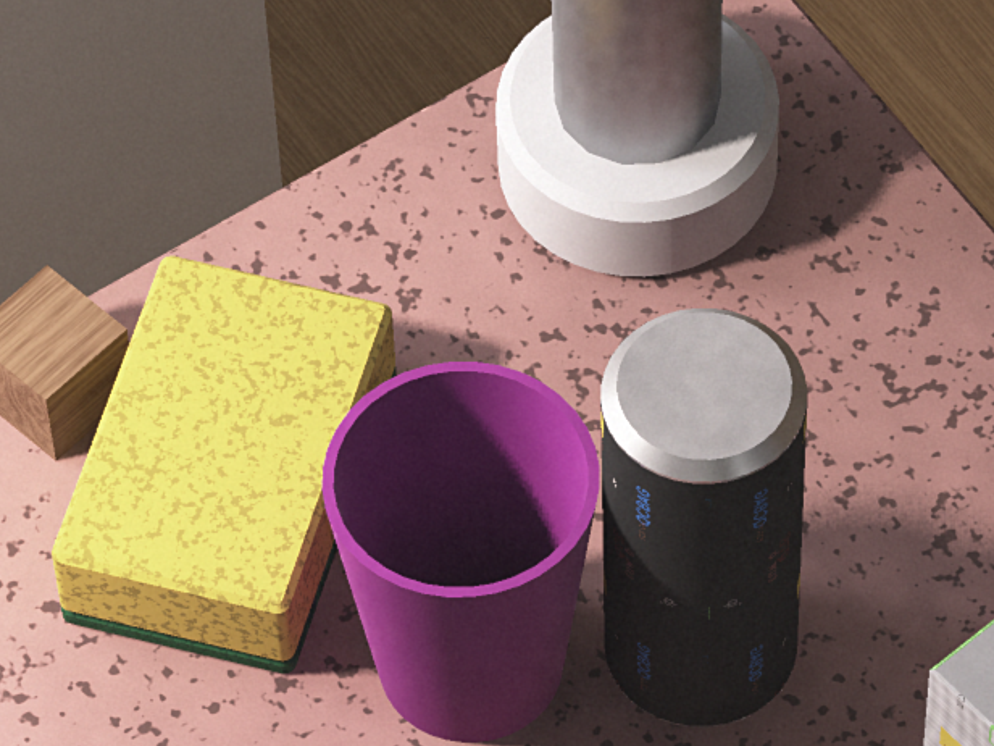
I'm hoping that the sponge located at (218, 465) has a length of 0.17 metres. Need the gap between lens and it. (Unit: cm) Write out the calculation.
True size ≈ 10.9 cm
Opposite edges: (161, 645), (285, 282)
Size in the image = √((285 − 161)² + (645 − 282)²) = 384 px
Focal length ≈ 5870 px
Distance from the camera = focal length × true size / size in the image = 5870 × 10.9 / 384 = 166.6 cm
